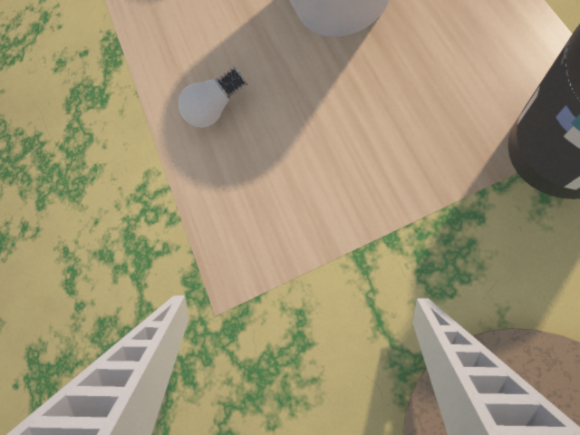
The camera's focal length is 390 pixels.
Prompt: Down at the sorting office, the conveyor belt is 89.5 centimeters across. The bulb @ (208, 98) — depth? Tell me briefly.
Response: Somewhere near 21.6 centimeters.

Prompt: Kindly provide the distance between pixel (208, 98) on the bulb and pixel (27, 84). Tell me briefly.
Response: They're about 16.9 centimeters apart.

